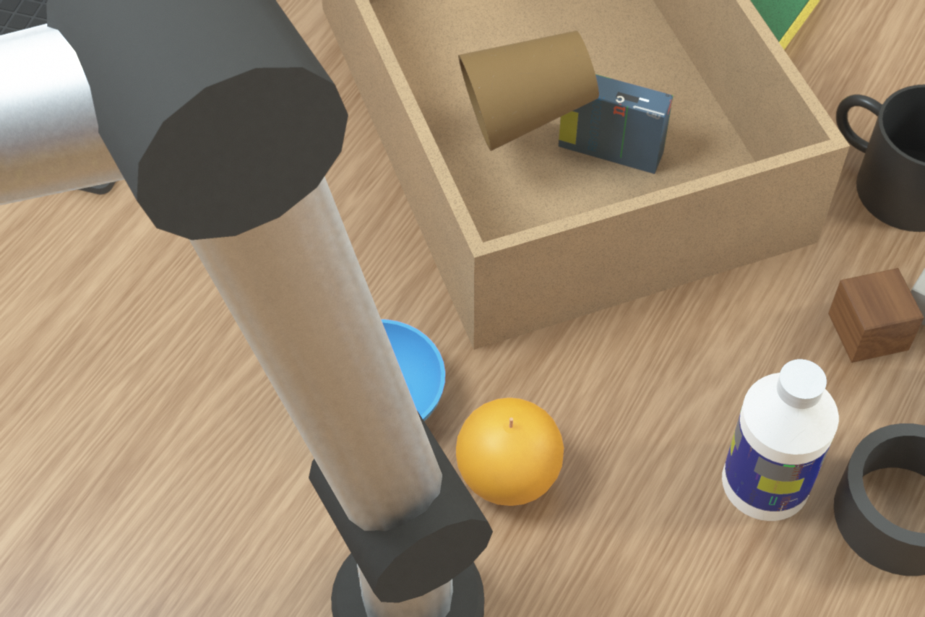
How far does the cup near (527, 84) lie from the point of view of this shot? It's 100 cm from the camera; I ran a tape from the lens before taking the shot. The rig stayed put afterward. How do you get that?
Distance = 100.0 cm (given)
There's nothing to calculate: the depth is 100.0 cm.
